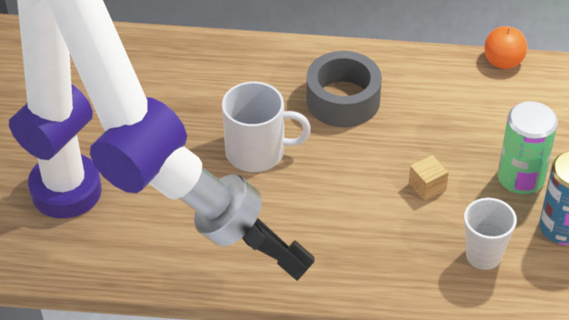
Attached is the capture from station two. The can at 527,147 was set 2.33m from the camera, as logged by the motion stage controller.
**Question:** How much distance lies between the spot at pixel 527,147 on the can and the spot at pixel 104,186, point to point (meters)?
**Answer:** The segment joining the spot at pixel 527,147 on the can and the spot at pixel 104,186 has a length of 0.78m.

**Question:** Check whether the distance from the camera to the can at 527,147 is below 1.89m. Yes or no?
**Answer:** no

